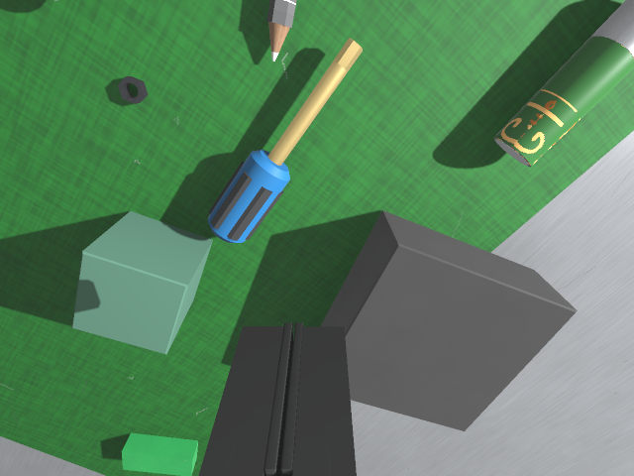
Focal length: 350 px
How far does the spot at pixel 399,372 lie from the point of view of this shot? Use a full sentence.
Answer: The spot at pixel 399,372 sits 18.5 centimeters from the camera.
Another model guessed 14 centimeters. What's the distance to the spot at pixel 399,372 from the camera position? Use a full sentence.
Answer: The z-distance from the camera to the spot at pixel 399,372 is 18.5 centimeters.
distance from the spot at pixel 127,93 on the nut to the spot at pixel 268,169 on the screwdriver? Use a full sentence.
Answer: From the spot at pixel 127,93 on the nut to the spot at pixel 268,169 on the screwdriver it is 7.1 centimeters.
